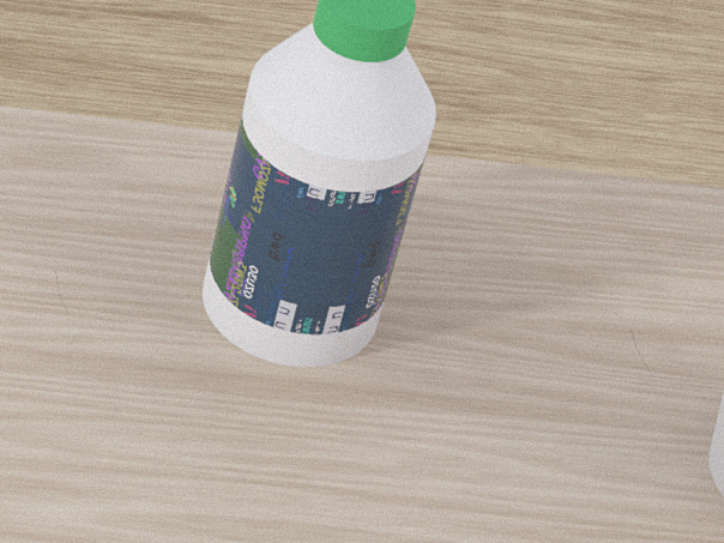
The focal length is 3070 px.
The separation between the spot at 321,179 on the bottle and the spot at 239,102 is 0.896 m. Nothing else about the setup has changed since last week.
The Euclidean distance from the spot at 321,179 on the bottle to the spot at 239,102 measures 0.896 m.
